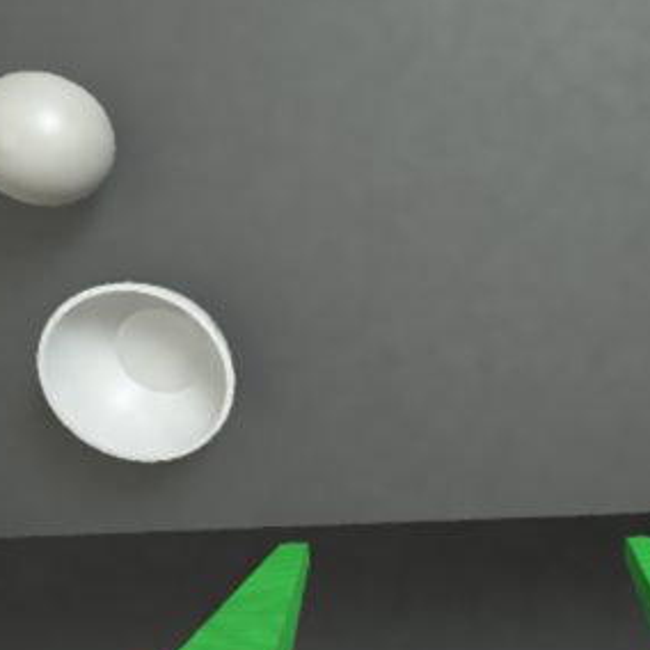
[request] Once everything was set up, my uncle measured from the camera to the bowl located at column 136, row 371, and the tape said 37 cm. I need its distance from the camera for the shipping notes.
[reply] Depth: 37 cm.
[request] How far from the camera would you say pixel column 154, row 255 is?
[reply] It's 34.9 cm away.
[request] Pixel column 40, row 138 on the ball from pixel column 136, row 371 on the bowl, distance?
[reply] 13.5 cm
